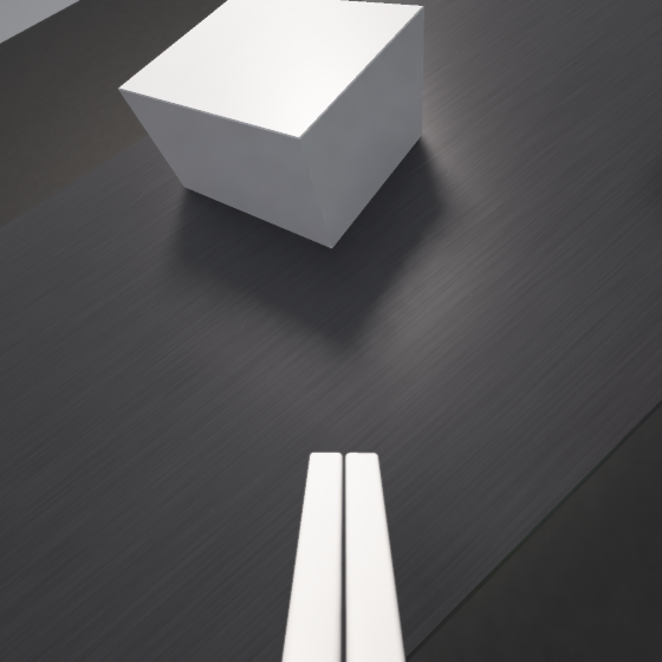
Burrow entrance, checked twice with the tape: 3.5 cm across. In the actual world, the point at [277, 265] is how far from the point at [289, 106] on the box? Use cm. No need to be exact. 11 cm.
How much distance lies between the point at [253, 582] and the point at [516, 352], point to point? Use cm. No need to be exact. 19 cm.
